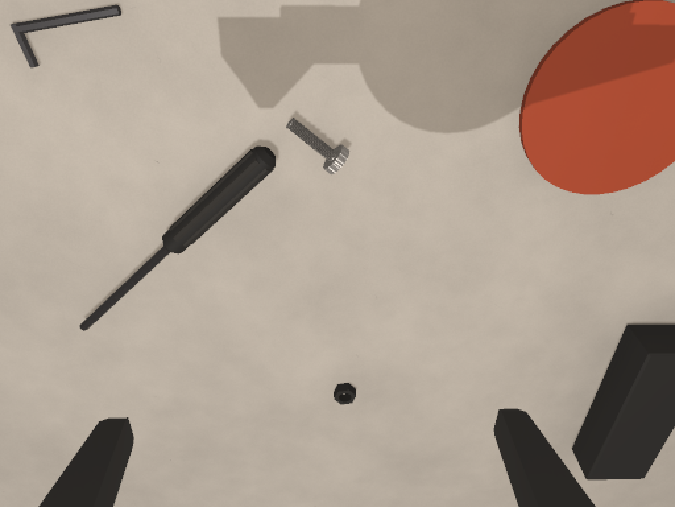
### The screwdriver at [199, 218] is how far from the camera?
Depth: 25.9 centimetres.

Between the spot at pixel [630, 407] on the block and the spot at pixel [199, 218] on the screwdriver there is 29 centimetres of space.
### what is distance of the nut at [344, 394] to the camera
The depth is 36.1 centimetres.

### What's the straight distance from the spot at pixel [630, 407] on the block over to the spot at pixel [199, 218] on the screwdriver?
I get 29 centimetres.

